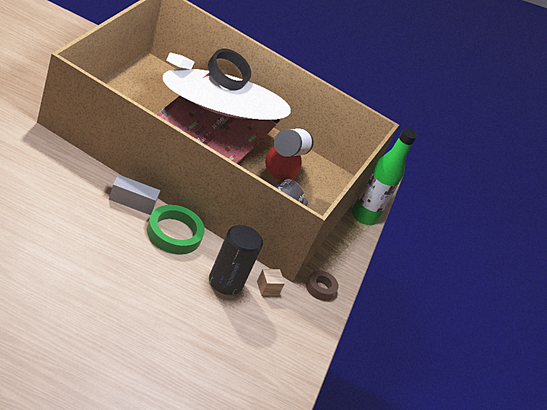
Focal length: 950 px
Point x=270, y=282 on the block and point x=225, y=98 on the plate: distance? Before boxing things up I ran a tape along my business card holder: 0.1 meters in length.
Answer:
about 0.42 meters
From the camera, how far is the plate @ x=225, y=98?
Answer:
about 1.94 meters
